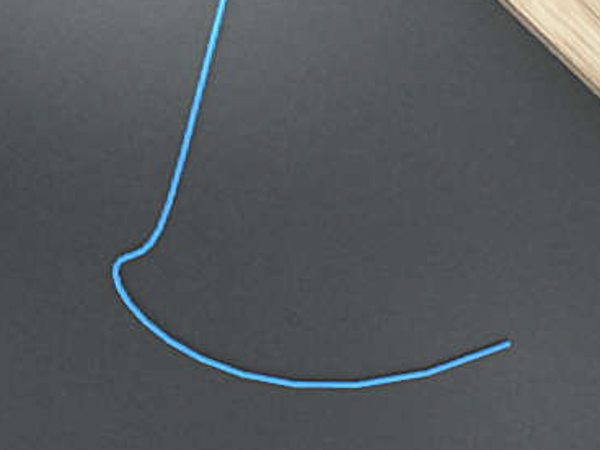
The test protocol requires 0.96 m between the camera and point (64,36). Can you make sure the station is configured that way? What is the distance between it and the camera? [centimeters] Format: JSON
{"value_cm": 39.6}

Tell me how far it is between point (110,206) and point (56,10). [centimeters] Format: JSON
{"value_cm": 9.3}

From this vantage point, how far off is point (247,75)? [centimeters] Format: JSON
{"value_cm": 39.6}

